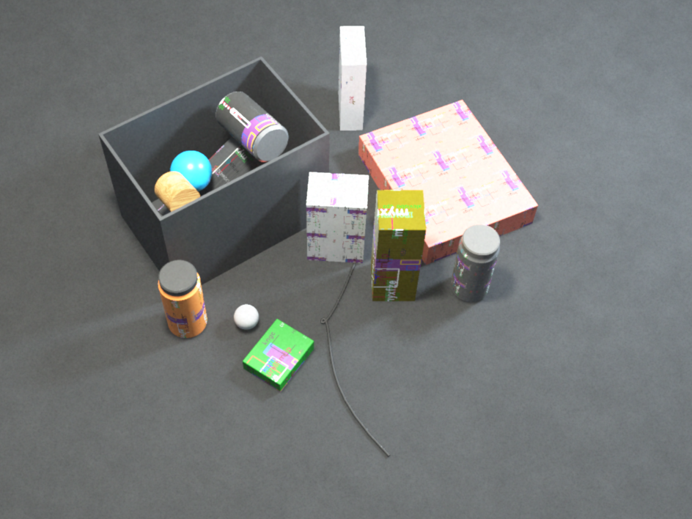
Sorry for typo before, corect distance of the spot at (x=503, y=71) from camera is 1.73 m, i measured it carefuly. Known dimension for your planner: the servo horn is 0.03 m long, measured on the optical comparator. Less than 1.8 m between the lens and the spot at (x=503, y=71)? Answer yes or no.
Yes
